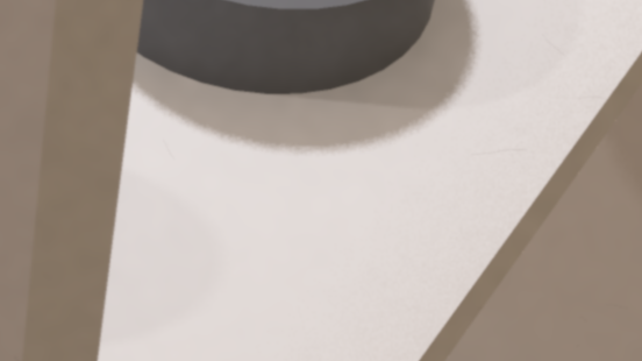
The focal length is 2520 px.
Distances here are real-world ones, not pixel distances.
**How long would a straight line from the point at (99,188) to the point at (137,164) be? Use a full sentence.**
Measured in 3D, the distance from the point at (99,188) to the point at (137,164) is 7.4 inches.

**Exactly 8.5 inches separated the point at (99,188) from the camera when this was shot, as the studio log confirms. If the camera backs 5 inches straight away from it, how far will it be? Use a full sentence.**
Going by the figure you gave, it's 13.5 inches.

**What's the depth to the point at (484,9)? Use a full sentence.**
In camera coordinates, the point at (484,9) has a depth of 17.4 inches.

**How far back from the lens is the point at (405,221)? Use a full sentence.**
The camera is separated from the point at (405,221) by 15.9 inches.

